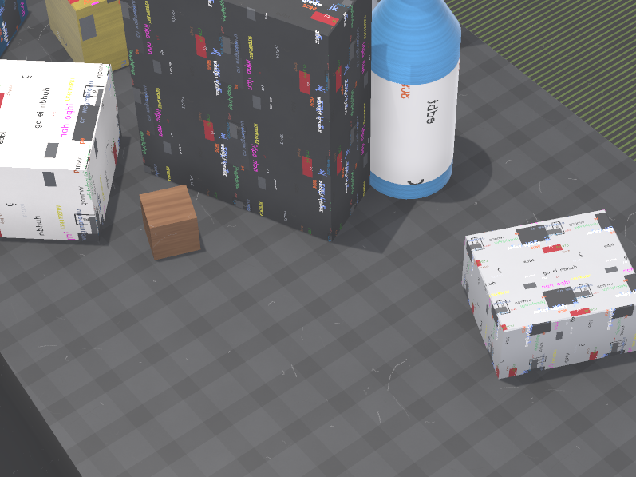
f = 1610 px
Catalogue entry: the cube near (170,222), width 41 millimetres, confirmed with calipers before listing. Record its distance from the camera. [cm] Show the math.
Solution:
Actual span = 4.1 cm (as stated)
Endpoints: (145, 227), (195, 216)
Span in pixels = √((195 − 145)² + (227 − 216)²) = 51 px
Distance = focal length × actual span / span in pixels = 1610 × 4.1 / 51 = 129.4 cm
